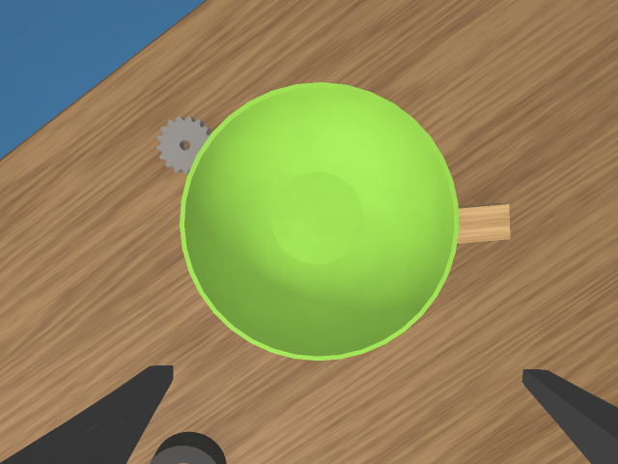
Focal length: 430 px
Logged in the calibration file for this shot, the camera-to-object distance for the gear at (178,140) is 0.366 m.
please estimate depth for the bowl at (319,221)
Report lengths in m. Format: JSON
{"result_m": 0.383}
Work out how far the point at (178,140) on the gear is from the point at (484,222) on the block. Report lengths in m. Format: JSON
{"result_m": 0.266}
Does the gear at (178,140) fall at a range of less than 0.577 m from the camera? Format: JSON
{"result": true}
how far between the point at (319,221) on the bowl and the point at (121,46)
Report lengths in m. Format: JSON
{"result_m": 1.091}
